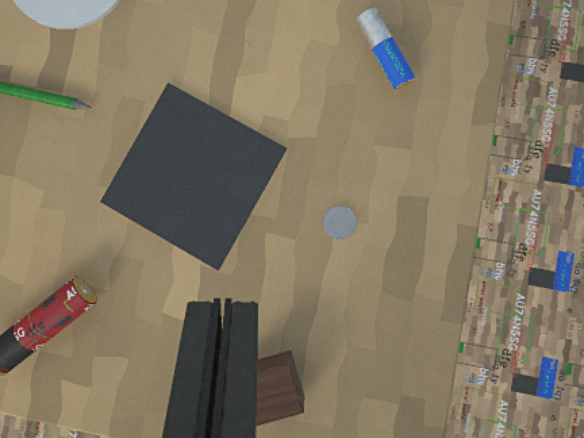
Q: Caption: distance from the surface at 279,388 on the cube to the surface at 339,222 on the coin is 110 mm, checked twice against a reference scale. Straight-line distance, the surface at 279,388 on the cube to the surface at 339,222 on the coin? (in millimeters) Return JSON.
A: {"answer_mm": 110}
